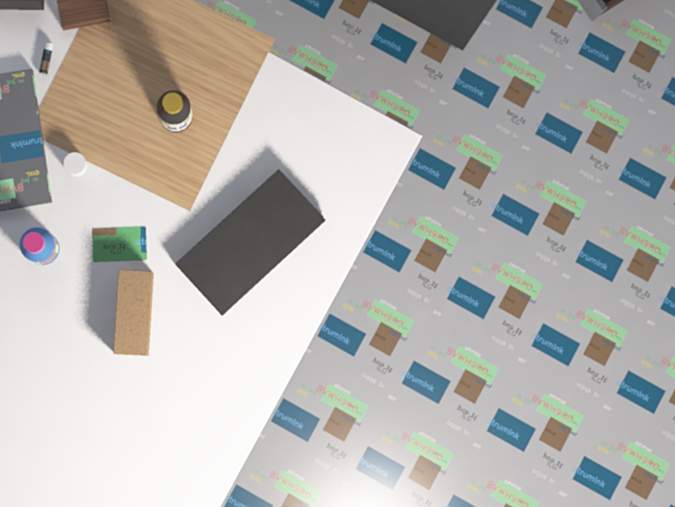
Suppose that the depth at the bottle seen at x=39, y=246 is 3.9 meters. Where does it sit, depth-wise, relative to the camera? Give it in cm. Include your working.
Distance = 390.0 cm, as given
No estimate is needed, so the answer is 390.0 cm.
